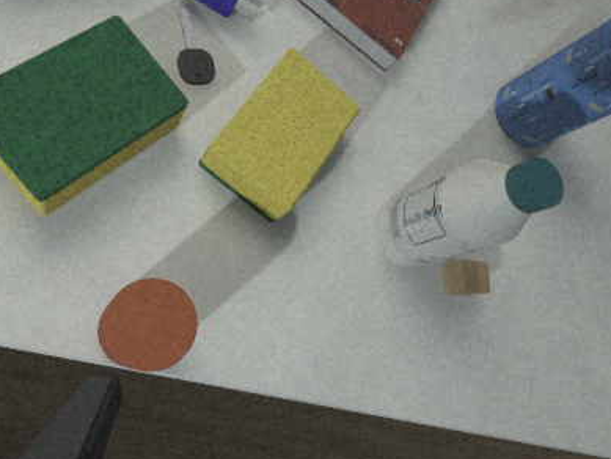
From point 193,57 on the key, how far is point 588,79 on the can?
approximately 29.7 cm
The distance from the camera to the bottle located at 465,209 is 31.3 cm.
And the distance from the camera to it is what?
31.3 cm
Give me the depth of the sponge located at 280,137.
approximately 33.9 cm
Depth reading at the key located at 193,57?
approximately 35.9 cm
